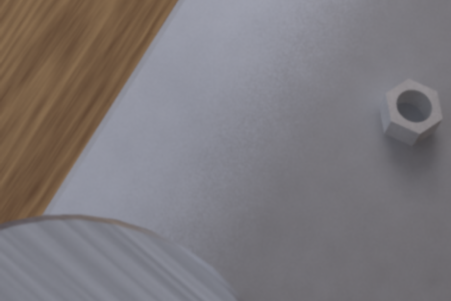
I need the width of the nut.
approximately 0.7 inches
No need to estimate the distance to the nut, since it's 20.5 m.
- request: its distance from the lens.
That 20.5 m doesn't fit this picture. I'd estimate 20.5 inches.
